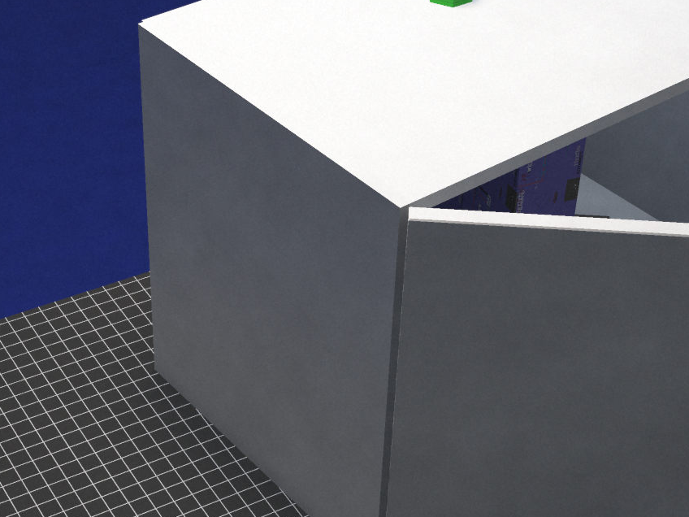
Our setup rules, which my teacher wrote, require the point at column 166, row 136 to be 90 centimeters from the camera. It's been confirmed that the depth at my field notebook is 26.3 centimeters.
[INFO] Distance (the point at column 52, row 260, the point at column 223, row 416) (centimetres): 176.6
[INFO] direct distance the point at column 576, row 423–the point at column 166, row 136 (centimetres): 36.6
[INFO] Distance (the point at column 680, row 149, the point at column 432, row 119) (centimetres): 48.6
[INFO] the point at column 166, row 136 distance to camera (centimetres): 113.9
